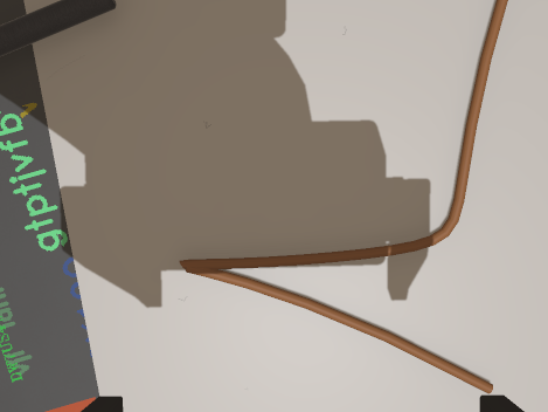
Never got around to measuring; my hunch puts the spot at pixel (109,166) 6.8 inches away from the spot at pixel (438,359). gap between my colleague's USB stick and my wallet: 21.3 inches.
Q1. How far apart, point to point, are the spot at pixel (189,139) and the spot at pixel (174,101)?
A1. 0.6 inches

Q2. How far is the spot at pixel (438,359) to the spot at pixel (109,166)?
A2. 5.9 inches

